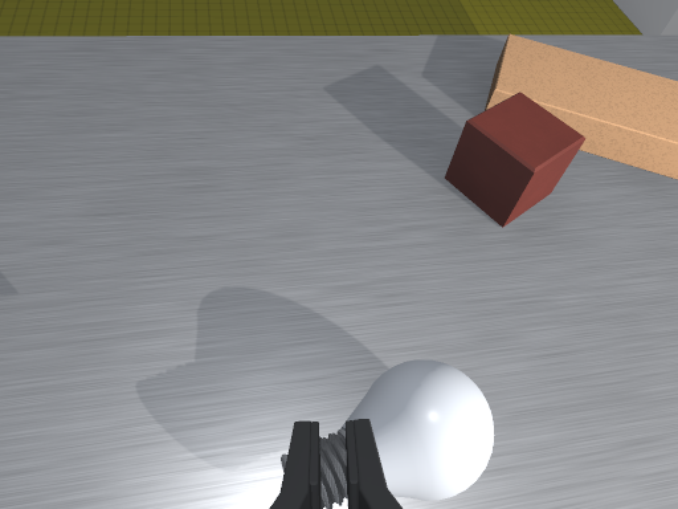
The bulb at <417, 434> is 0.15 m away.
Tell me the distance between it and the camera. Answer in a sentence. The distance from the camera to the bulb at <417, 434> is 0.15 m.
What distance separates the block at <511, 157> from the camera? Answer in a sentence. The camera is separated from the block at <511, 157> by 0.23 m.
